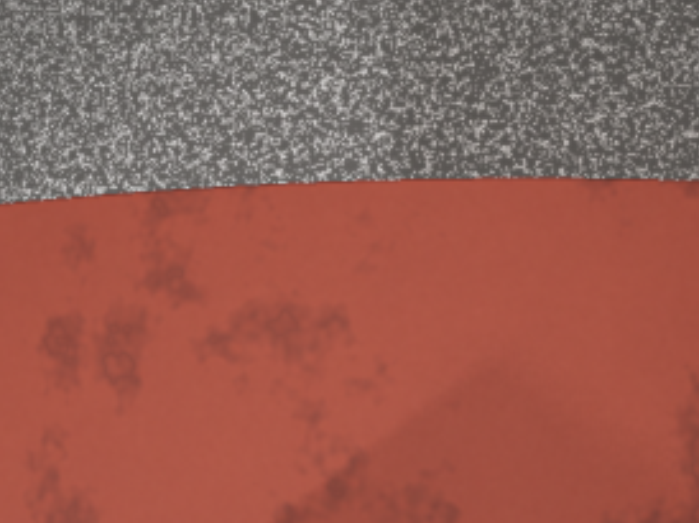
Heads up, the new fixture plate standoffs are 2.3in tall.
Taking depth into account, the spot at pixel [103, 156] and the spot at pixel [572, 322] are 41.7in apart.
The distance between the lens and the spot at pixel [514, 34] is 48.3in.
